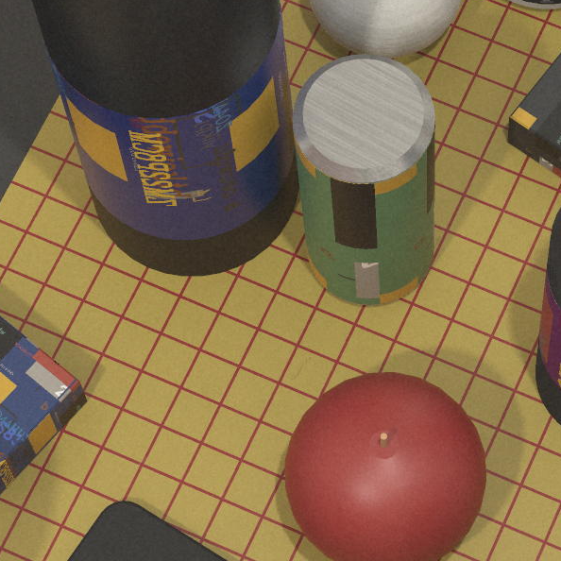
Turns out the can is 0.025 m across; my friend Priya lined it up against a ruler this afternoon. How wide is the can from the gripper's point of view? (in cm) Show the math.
True size ≈ 2.5 cm, as given
Answer: 2.5 cm
